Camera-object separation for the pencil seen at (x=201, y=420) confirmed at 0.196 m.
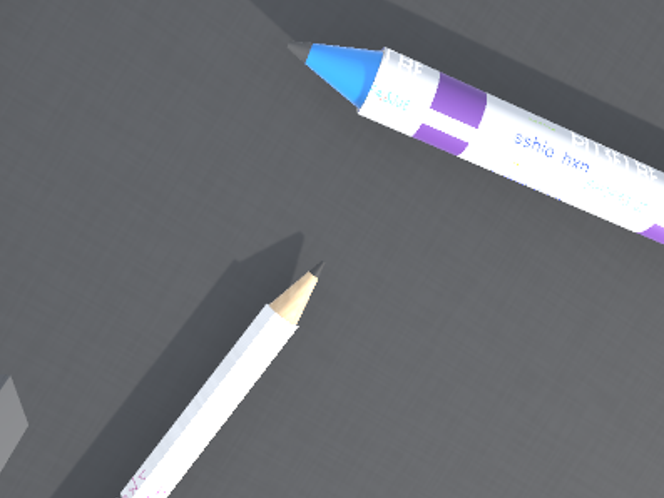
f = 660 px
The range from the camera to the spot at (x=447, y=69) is 0.204 m.
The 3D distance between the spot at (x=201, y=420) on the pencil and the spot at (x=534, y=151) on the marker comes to 0.126 m.
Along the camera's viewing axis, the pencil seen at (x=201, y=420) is 0.196 m out.
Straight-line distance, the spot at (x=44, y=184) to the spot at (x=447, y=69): 0.126 m.
